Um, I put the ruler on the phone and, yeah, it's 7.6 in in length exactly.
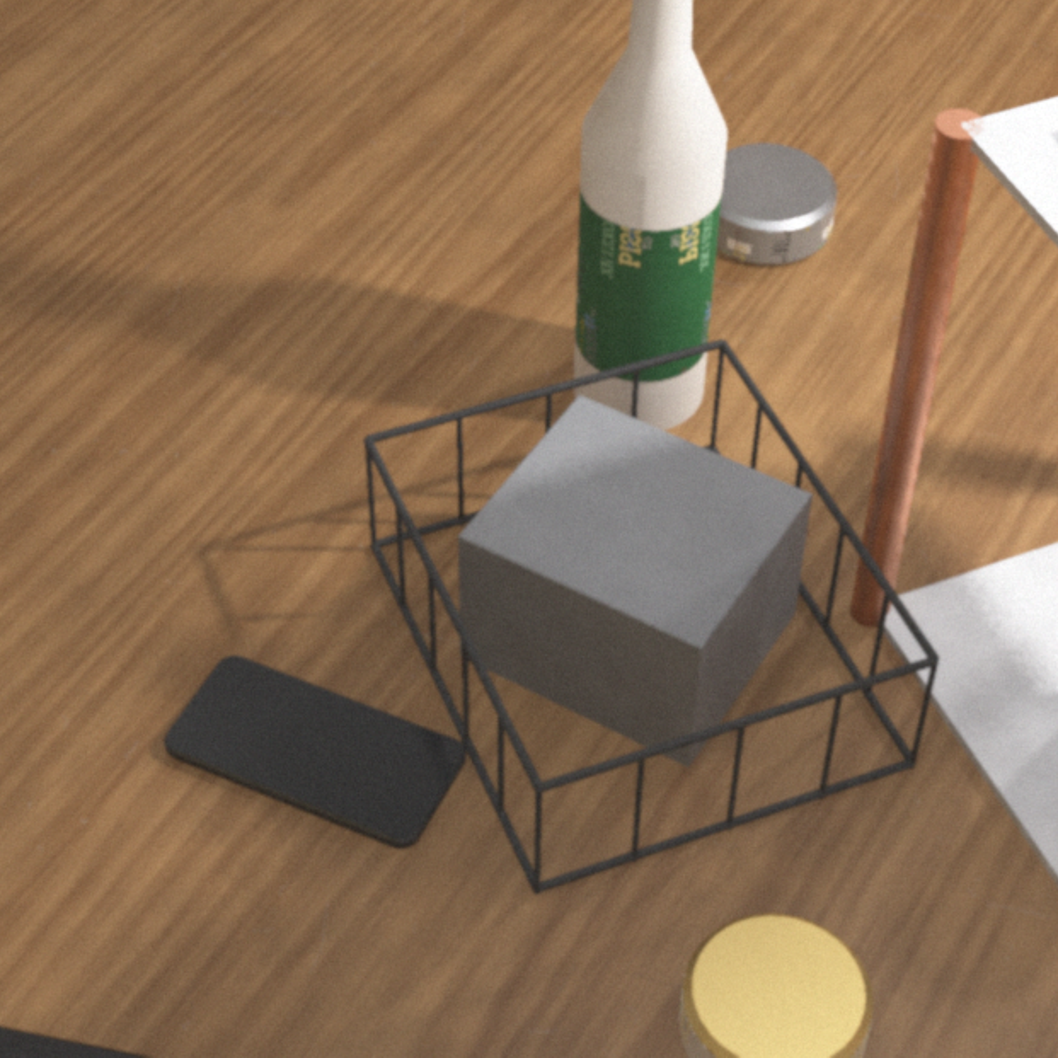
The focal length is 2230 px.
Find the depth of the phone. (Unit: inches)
about 59.8 in
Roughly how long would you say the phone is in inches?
7.6 in
